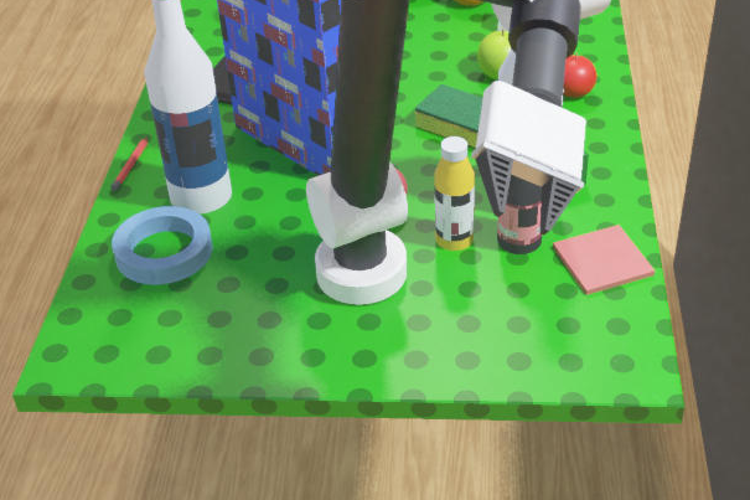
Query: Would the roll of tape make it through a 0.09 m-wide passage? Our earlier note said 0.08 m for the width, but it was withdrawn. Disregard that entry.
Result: no
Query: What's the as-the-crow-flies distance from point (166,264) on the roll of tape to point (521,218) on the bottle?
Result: 0.41 m
